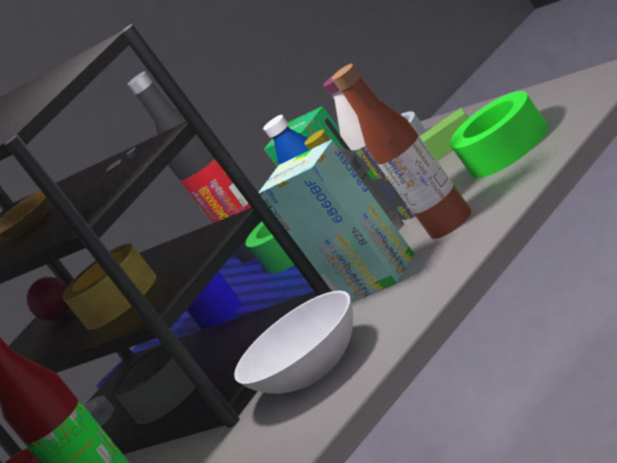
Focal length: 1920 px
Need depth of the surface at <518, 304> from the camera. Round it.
It's roughly 14 ft from the lens.
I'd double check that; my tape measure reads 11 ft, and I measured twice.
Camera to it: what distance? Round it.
That's given as 11 ft.
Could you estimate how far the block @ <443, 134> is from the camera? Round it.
It's 7 ft away.
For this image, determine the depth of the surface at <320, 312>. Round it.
Depth: 6 ft.
